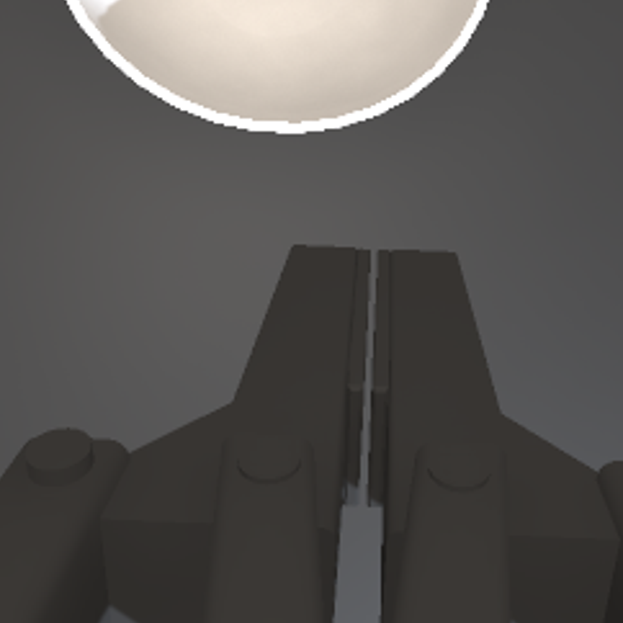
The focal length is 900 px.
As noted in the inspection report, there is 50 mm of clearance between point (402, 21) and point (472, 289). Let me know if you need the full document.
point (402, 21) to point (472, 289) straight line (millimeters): 50
